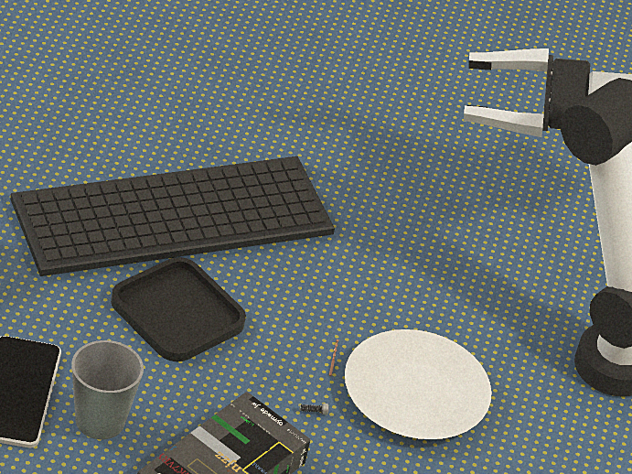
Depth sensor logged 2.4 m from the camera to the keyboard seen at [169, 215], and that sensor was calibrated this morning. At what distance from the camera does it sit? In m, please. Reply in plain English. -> Along the camera's viewing axis, the keyboard seen at [169, 215] is 2.4 m out.
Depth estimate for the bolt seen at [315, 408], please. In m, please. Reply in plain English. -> Seen from the camera, the bolt seen at [315, 408] lies at a depth of 2.2 m.
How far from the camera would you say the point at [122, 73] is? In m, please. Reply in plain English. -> The point at [122, 73] has a depth from the camera of 2.6 m.
